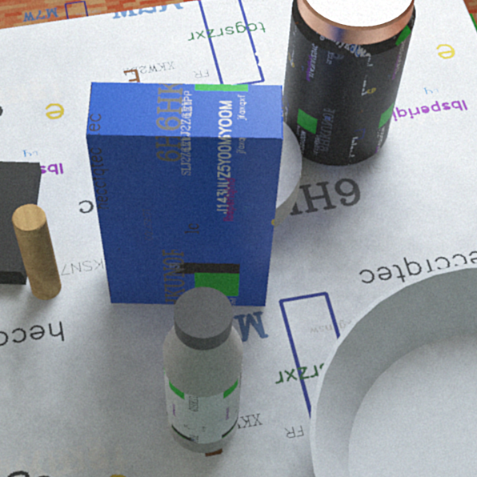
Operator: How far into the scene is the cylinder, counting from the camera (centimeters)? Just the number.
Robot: 63.3
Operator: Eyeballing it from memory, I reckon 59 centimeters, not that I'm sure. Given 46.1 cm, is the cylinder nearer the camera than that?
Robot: no
